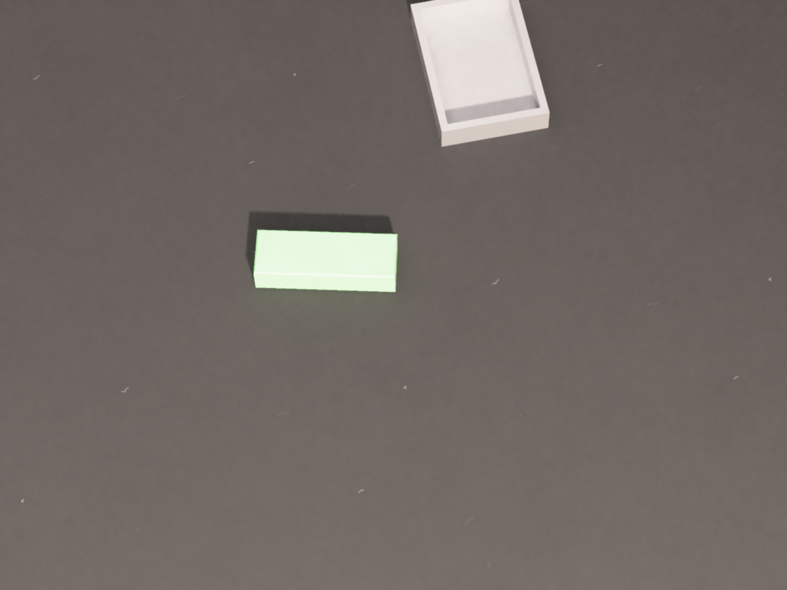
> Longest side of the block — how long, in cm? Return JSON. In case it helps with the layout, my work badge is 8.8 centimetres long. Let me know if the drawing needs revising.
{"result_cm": 8}
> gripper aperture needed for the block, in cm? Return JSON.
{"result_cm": 3.3}
